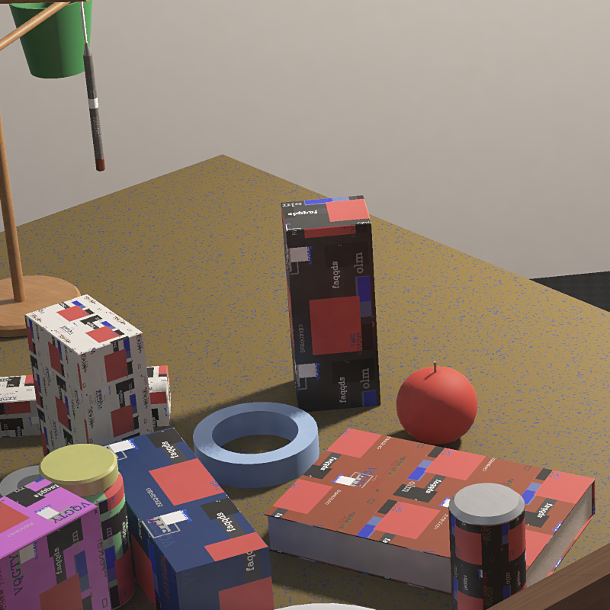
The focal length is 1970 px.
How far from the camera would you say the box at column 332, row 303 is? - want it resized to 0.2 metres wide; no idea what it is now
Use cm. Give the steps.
Physical size ≈ 7.7 cm
Edges: (288, 307), (375, 300)
Size in the image = √((375 - 288)² + (307 - 300)²) = 87 px
Depth = focal length · physical size / size in the image = 1970 · 7.7 / 87 = 174.4 cm
